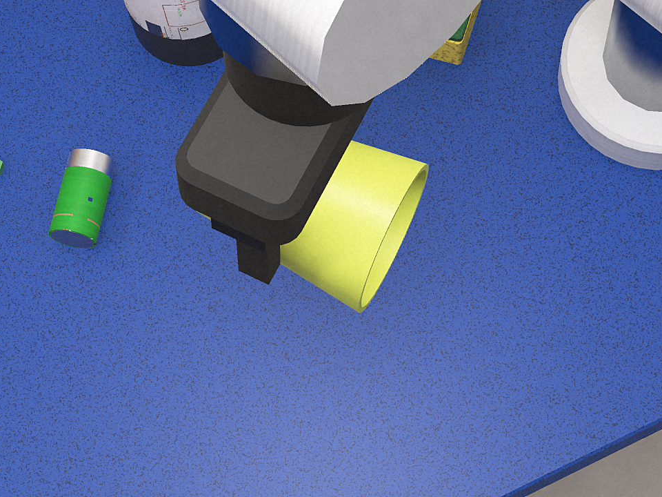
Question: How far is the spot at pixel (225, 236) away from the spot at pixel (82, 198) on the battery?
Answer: A straight line from the spot at pixel (82, 198) on the battery to the spot at pixel (225, 236) would be 0.101m long.

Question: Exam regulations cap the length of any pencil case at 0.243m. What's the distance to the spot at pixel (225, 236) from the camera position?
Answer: Along the camera's viewing axis, the spot at pixel (225, 236) is 1.127m out.

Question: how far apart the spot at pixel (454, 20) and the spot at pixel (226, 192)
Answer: As the crow flies, the spot at pixel (454, 20) to the spot at pixel (226, 192) is 0.121m.

